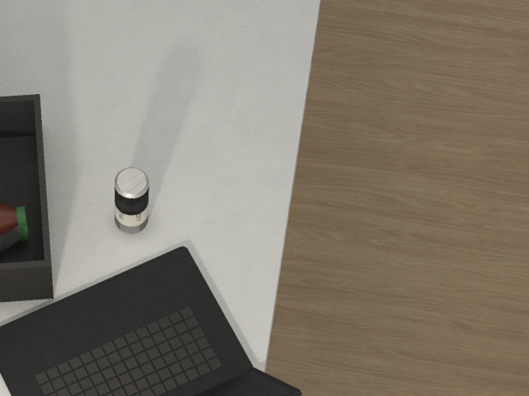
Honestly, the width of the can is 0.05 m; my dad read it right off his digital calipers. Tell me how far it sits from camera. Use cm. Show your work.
True size: about 5.0 cm (given)
Opposite edges: (115, 200), (148, 200)
Size in pixels = 148 - 115 = 33 px
Focal length: about 2120 px
Distance from the camera = focal length * true size / size in pixels = 2120 * 5.0 / 33 = 321.2 cm
